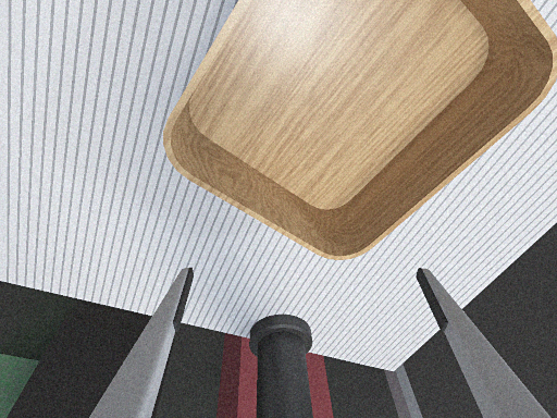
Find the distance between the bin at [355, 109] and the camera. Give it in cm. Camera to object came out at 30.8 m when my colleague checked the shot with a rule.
I think there's been a mix-up: it looks like 30.8 cm, not 30.8 m.
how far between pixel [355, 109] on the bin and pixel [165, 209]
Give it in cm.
21.9 cm
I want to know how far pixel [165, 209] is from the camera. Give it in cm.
36.4 cm
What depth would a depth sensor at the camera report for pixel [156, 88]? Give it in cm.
29.4 cm
